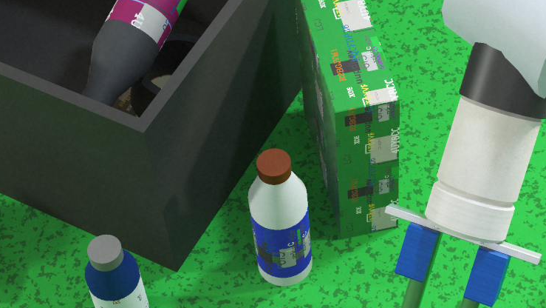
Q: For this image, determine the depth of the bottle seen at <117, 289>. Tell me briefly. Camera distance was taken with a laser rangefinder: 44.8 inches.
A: That's 44.8 inches.
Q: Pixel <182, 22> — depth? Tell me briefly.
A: 56.7 inches.
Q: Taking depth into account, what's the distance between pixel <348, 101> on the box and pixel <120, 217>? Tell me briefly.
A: 10.2 inches
